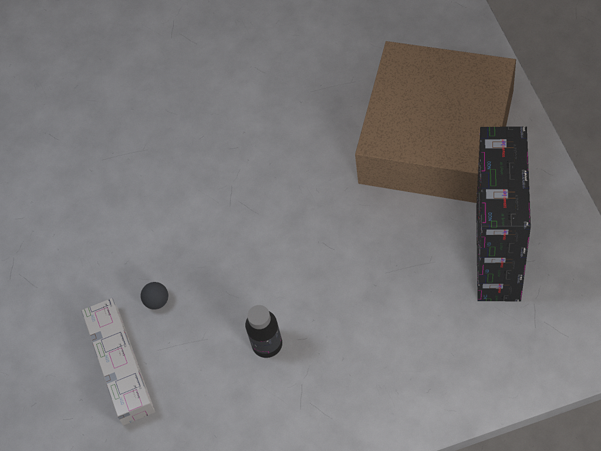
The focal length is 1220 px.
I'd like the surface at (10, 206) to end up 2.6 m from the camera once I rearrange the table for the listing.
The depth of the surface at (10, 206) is 1.9 m.
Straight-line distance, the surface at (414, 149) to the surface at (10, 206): 0.6 m.
